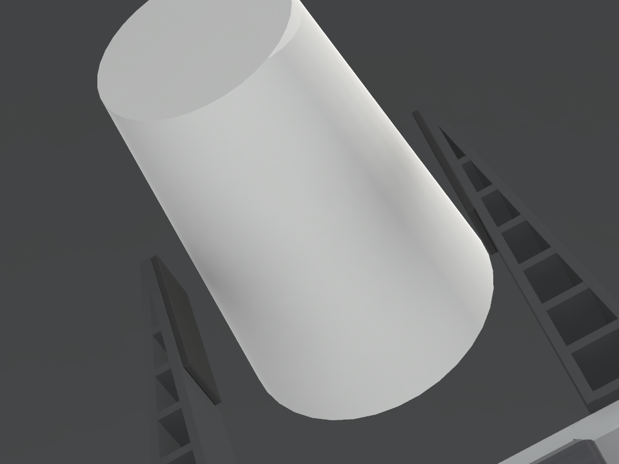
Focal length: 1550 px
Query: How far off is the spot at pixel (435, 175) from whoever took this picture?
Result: 2069 millimetres.
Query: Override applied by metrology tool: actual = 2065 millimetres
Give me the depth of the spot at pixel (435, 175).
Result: 2065 millimetres.
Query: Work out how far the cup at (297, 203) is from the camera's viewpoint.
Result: 379 millimetres.
